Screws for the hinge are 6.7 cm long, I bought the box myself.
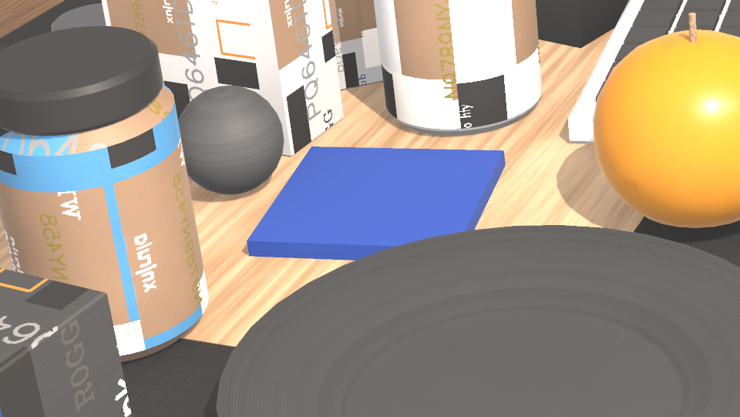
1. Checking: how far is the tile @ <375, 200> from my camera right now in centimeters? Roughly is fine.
71 cm.
